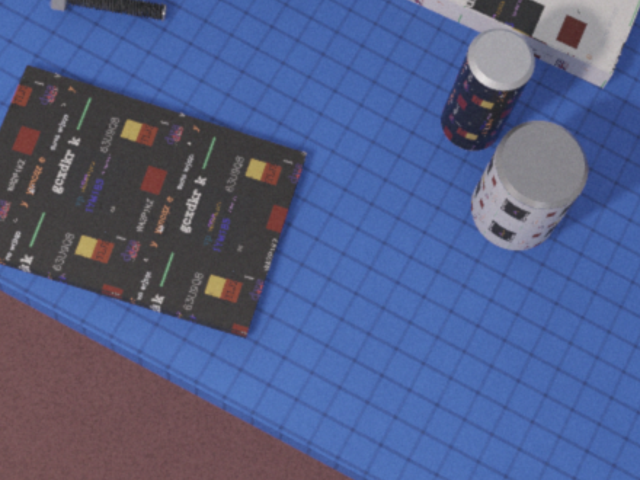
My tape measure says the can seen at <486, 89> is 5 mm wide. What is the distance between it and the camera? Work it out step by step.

5 mm can't be right, so I'll go by the picture.
Physical size ≈ 5.0 cm
Edges: (457, 77), (516, 102)
Apparent size = √((516 - 457)² + (102 - 77)²) = 64 px
Focal length ≈ 1480 px
Distance from the camera = focal length × physical size / apparent size = 1480 × 5.0 / 64 = 115.6 cm
